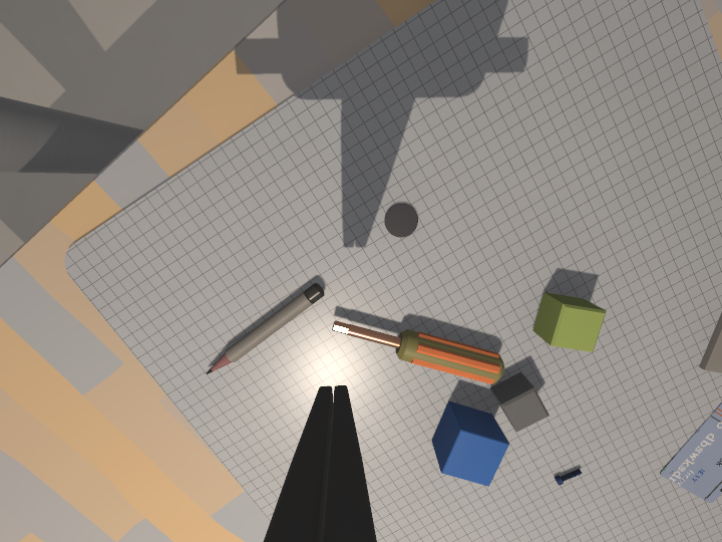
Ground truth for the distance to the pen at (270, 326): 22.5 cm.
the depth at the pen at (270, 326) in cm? 22.5 cm
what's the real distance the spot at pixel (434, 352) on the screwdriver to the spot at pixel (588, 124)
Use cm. 14.9 cm
